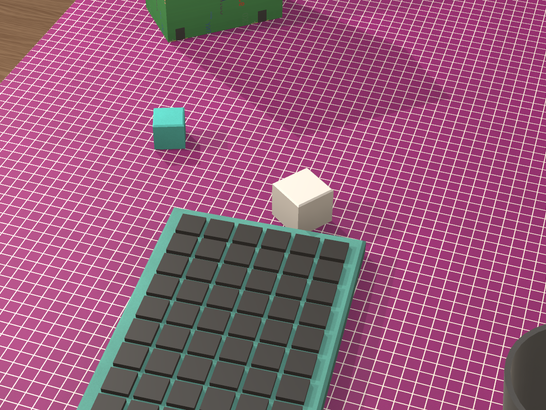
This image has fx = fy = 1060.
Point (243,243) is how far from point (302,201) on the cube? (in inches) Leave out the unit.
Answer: 1.9
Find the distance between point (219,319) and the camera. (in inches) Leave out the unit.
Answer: 24.6
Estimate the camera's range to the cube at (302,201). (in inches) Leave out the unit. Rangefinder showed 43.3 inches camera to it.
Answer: 43.3
